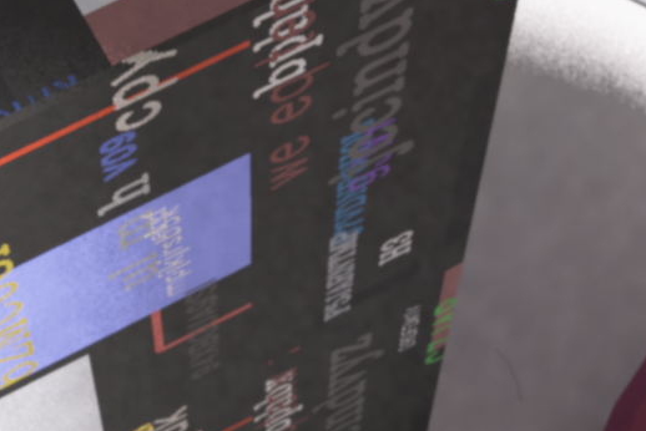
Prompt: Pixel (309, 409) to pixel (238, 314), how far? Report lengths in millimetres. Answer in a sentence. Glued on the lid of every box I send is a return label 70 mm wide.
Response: Measured point to point, pixel (309, 409) and pixel (238, 314) are 59 millimeters apart.

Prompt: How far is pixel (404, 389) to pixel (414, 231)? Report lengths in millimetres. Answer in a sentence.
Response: As the crow flies, pixel (404, 389) to pixel (414, 231) is 72 millimeters.

